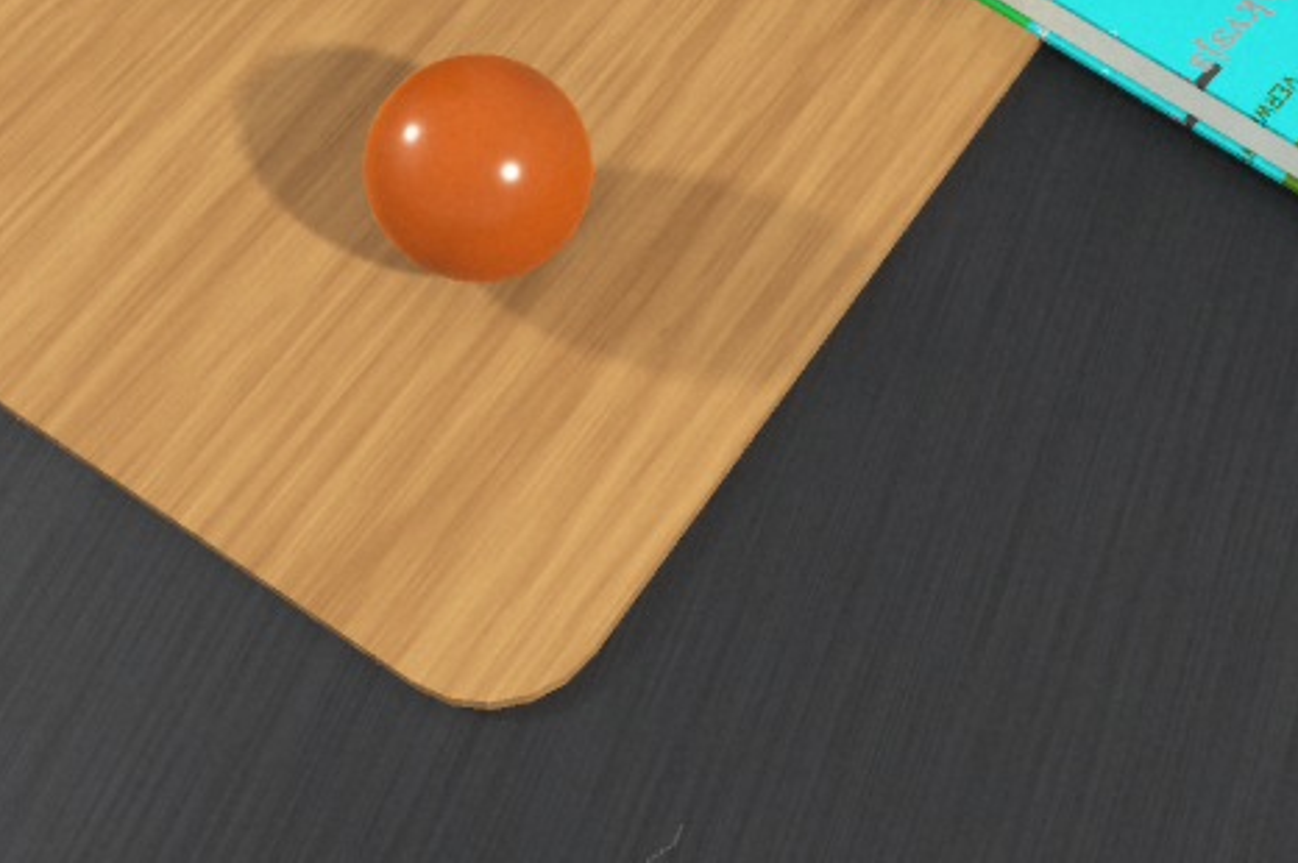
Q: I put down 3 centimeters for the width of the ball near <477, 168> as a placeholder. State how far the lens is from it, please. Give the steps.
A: Real size ≈ 3.0 cm
Opposite edges: (397, 86), (559, 248)
Size in the image = √((559 - 397)² + (248 - 86)²) = 229 px
Focal length ≈ 2100 px
Distance from the camera = focal length · real size / size in the image = 2100 · 3.0 / 229 = 27.5 cm
